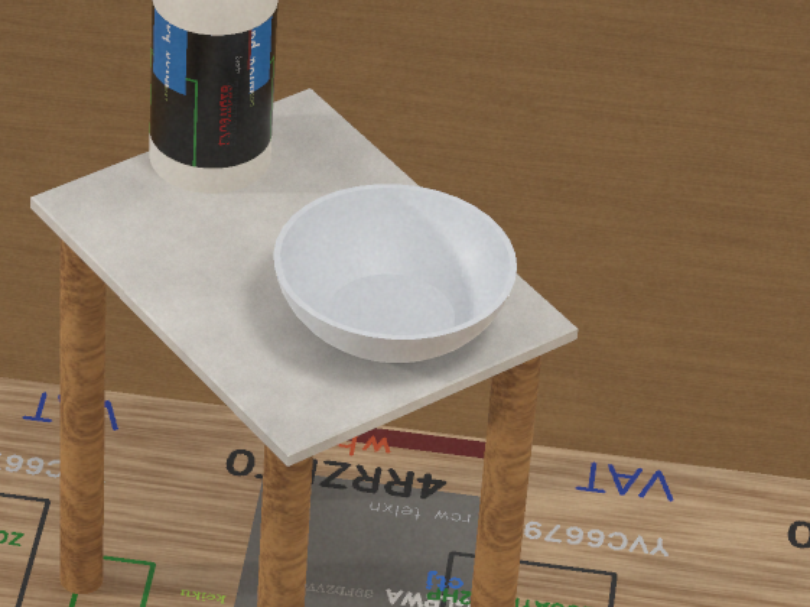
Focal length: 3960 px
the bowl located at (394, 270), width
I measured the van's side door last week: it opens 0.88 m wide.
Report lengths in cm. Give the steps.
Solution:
Distance ≈ 177.9 cm
Opposite edges: (276, 273), (516, 273)
Apparent size = 516 - 276 = 240 px
True size = distance × apparent size / focal length = 177.9 × 240 / 3960 = 10.8 cm
